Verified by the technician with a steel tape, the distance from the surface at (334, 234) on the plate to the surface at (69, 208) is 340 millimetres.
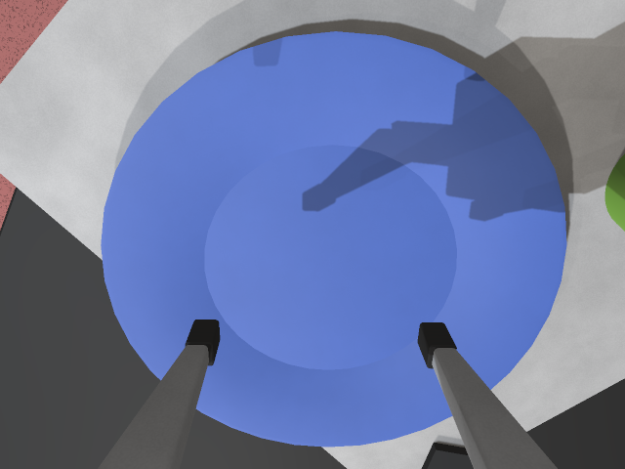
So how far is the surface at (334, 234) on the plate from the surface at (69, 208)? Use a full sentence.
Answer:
From the surface at (334, 234) on the plate to the surface at (69, 208) it is 340 millimetres.
